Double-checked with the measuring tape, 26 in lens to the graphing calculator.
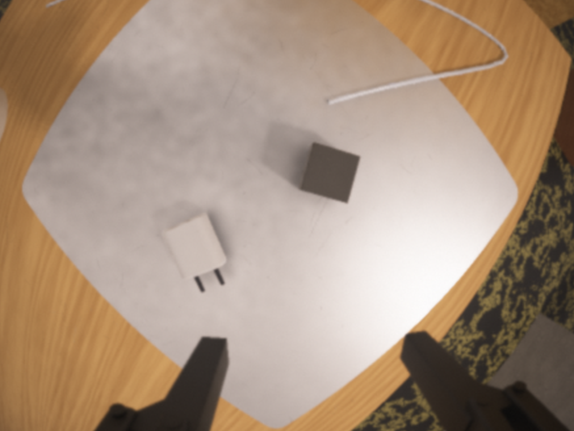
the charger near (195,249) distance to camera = 8 in
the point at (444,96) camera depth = 8 in
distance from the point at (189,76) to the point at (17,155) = 9 in
